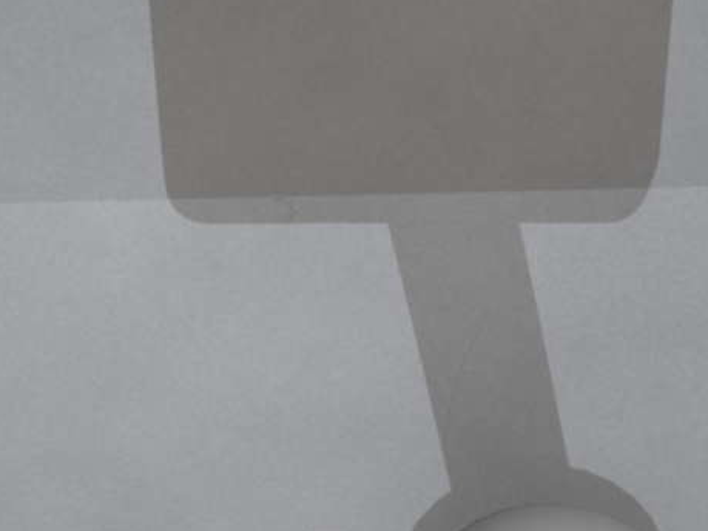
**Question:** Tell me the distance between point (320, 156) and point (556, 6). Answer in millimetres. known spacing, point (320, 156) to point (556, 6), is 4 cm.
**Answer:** 40 millimetres.

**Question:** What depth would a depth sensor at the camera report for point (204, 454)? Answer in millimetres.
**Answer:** 135 millimetres.

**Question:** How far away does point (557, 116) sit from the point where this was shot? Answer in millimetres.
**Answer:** 115 millimetres.

